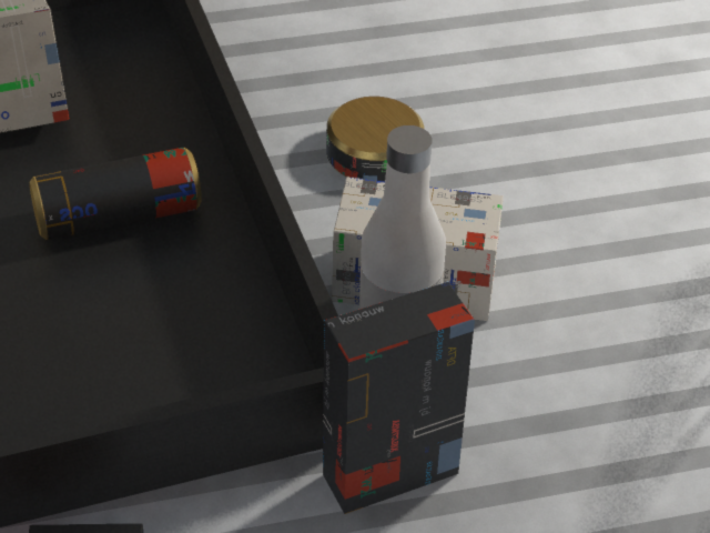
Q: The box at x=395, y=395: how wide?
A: Looks like 9.8 cm.
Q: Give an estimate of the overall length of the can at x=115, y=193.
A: Roughly 13.5 cm.
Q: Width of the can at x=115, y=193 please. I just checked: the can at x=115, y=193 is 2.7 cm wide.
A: 2.7 cm wide.
